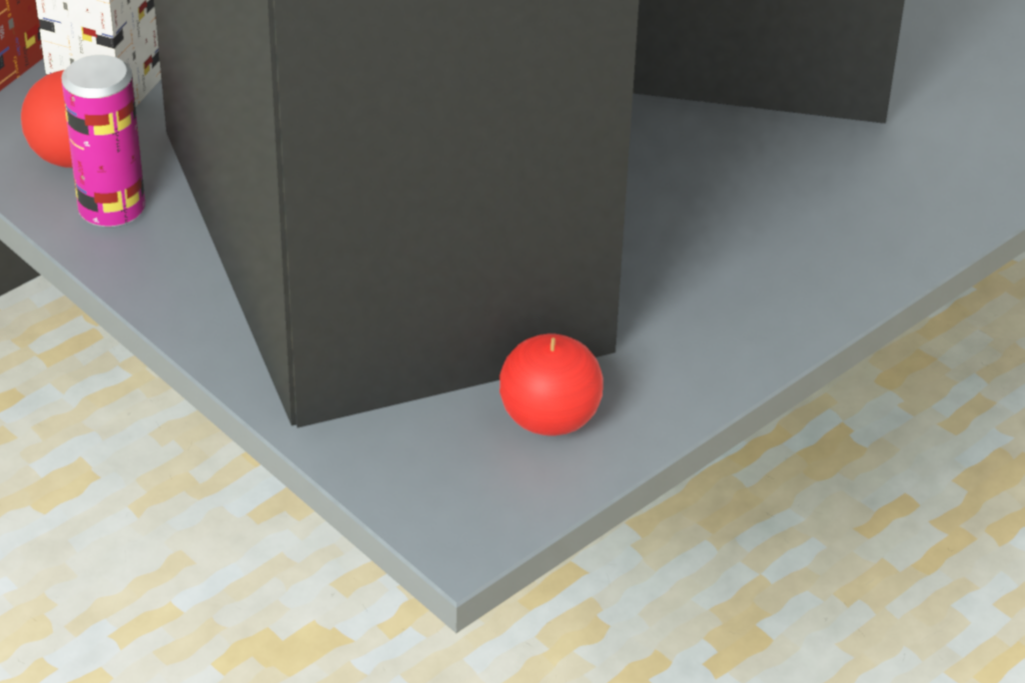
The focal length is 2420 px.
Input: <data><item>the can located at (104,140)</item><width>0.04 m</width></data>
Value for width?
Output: 0.04 m
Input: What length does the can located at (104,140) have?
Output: 0.11 m
